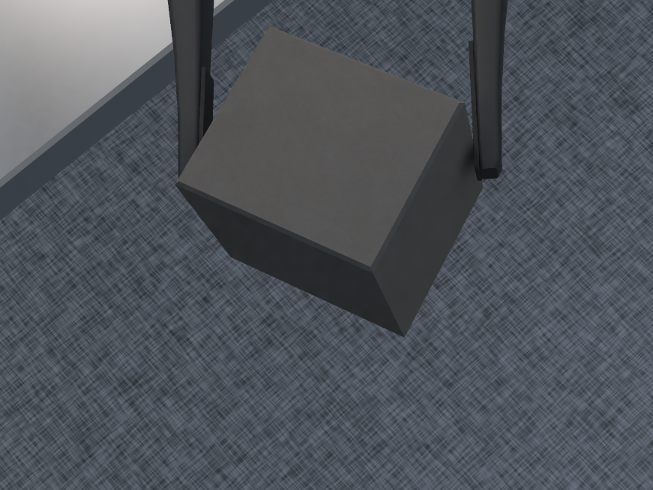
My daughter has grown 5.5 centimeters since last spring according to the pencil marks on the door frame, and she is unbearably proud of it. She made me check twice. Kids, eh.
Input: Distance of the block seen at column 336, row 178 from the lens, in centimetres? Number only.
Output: 22.5
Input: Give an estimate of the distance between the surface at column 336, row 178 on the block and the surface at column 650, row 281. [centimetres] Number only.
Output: 103.5
